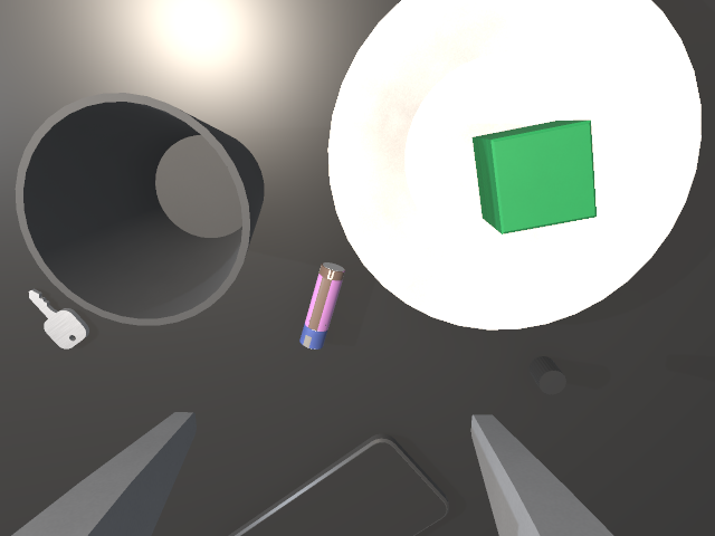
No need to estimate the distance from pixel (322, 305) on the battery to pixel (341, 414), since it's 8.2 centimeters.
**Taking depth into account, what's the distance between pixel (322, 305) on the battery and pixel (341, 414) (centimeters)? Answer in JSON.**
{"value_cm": 8.2}

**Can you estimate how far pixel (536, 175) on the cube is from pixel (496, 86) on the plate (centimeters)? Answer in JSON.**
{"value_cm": 6.2}

